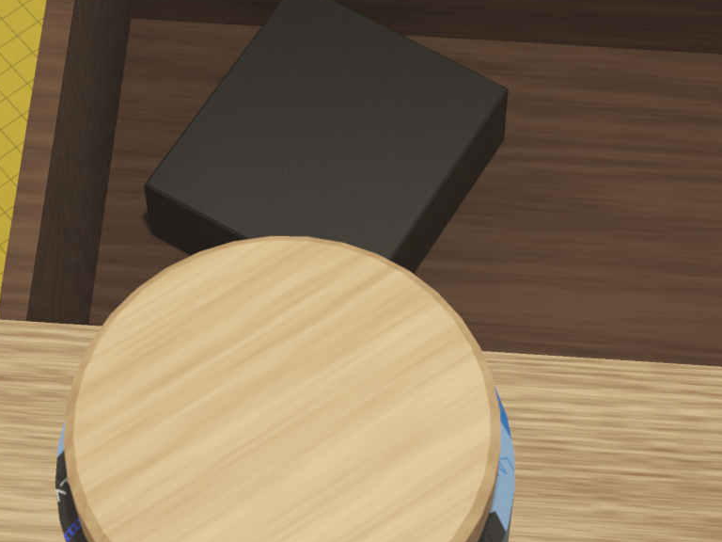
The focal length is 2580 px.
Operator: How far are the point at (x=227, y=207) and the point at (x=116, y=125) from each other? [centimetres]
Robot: about 7cm
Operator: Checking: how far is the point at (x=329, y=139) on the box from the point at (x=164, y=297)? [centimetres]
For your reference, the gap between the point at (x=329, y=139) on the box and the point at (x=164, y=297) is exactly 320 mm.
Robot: 32cm
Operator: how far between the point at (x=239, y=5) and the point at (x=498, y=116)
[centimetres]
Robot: about 9.8cm
